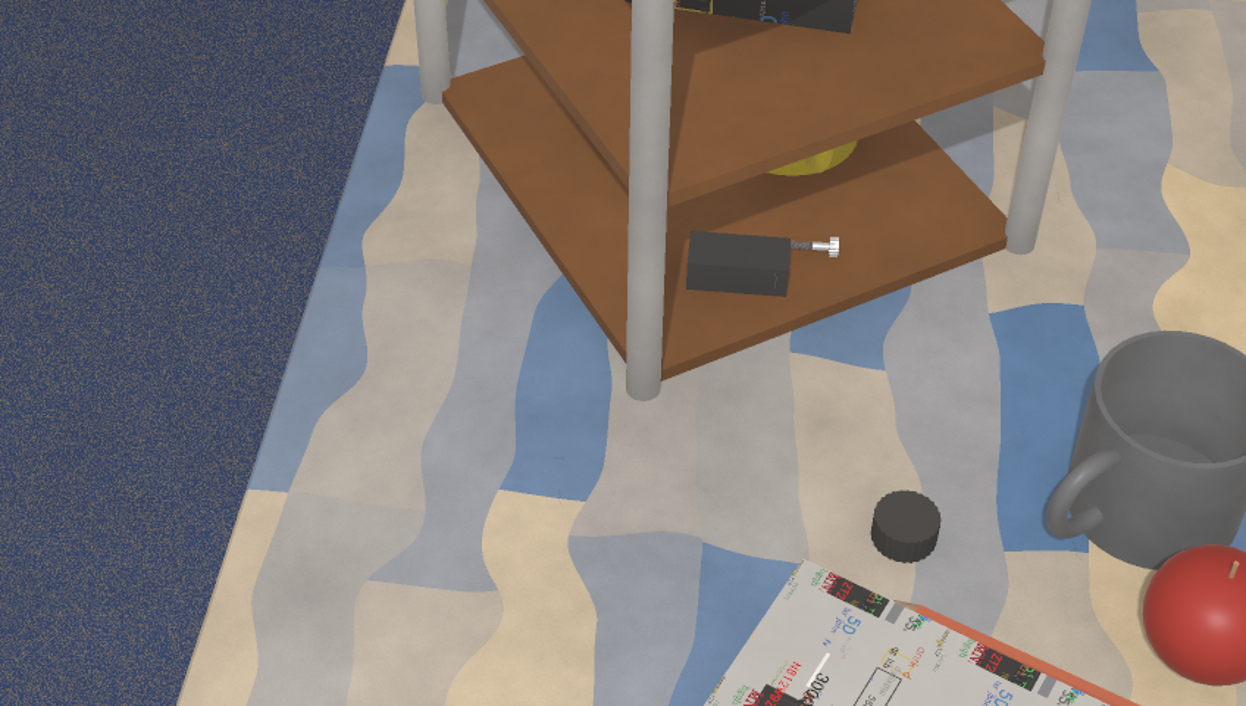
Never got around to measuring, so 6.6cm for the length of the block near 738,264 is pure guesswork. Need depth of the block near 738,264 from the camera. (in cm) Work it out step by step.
Real size ≈ 5.7 cm
Edge pixels: (687, 260), (788, 267)
Size in pixels = √((788 - 687)² + (267 - 260)²) = 101 px
Focal length ≈ 1930 px
Distance from the camera = focal length · real size / size in pixels = 1930 · 5.7 / 101 = 108.9 cm
